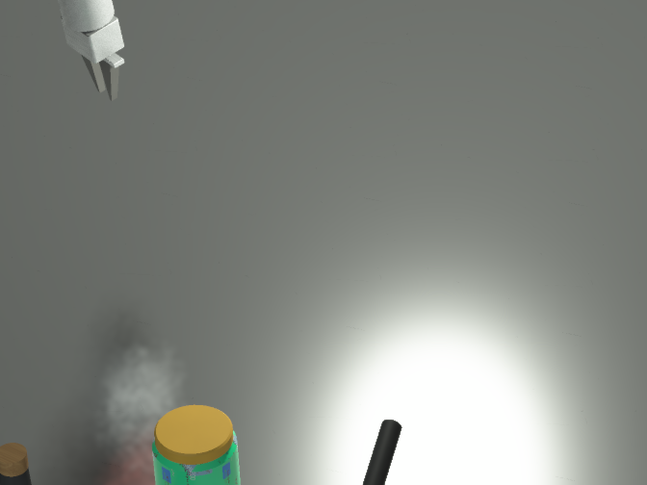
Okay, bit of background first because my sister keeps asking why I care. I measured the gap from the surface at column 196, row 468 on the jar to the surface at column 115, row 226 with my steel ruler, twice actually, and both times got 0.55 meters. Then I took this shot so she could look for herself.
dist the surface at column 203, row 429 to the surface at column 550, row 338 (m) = 0.46
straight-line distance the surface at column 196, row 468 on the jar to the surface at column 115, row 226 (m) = 0.55
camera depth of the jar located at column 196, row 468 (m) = 3.23
